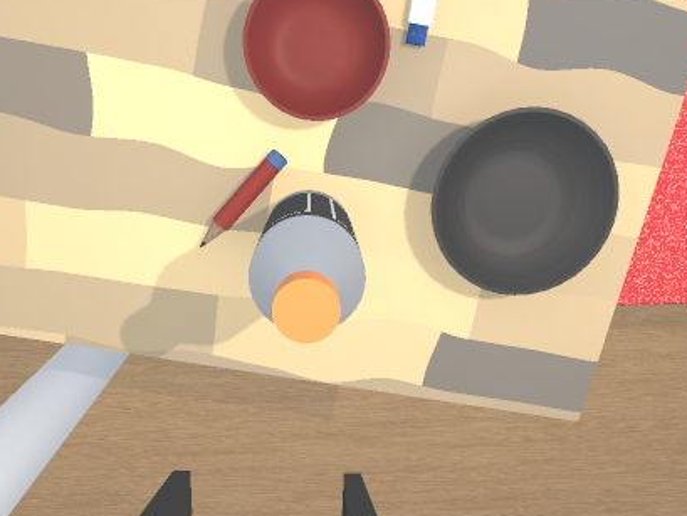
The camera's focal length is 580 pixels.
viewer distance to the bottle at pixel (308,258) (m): 0.27
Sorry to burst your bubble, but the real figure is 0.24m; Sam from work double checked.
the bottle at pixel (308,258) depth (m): 0.24
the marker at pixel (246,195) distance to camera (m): 0.34
